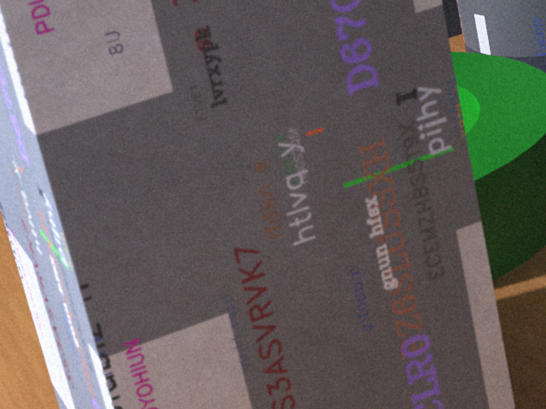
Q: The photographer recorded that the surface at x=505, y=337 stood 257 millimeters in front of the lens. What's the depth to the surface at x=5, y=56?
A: 181 millimeters
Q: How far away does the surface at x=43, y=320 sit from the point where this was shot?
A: 232 millimeters
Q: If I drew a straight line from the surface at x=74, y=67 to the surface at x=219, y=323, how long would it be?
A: 37 millimeters
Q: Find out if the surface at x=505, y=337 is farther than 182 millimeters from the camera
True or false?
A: True
